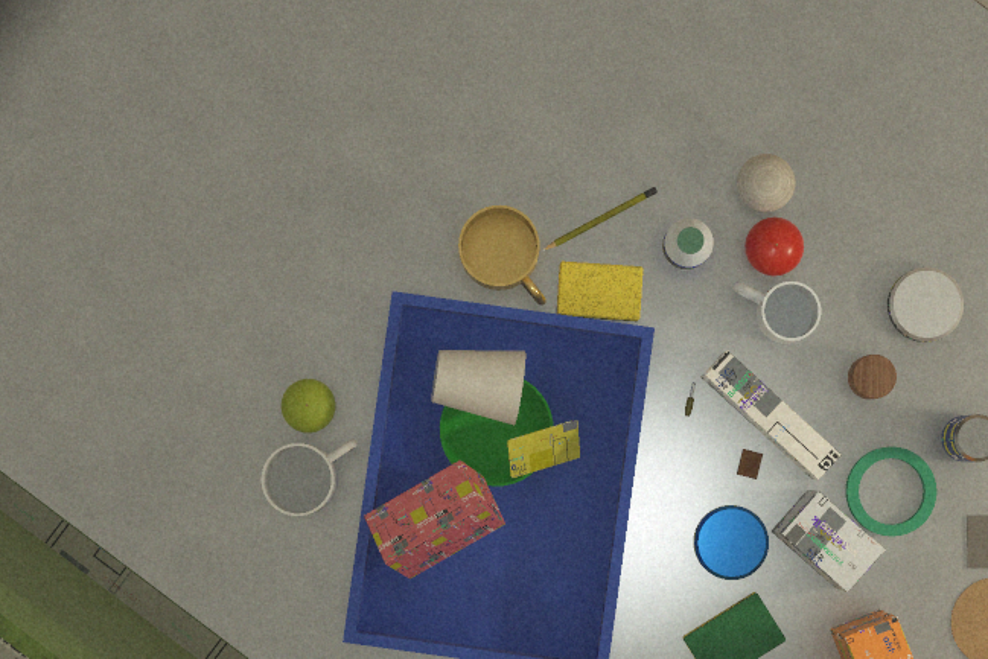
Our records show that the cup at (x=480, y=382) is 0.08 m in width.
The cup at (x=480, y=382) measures 0.08 m across.
